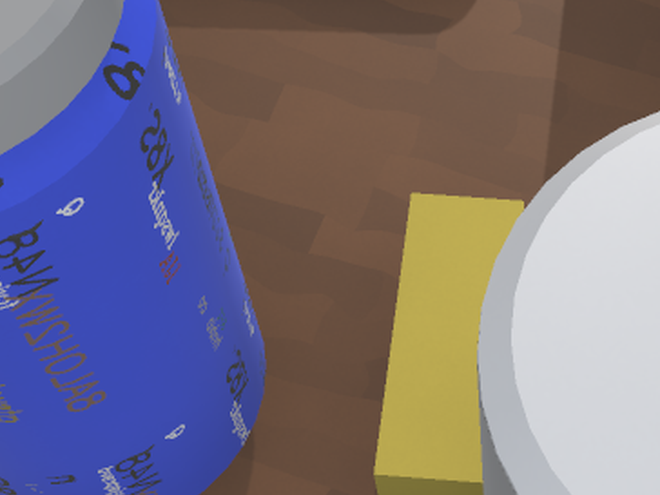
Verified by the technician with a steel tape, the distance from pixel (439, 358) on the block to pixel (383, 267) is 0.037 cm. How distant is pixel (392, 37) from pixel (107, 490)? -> ~0.122 metres
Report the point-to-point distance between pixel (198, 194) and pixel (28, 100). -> ~0.052 metres
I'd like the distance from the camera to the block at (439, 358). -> ~0.291 metres
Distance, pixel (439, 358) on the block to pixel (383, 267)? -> Roughly 0.037 metres. The 0.037 cm figure must have the wrong number or unit.
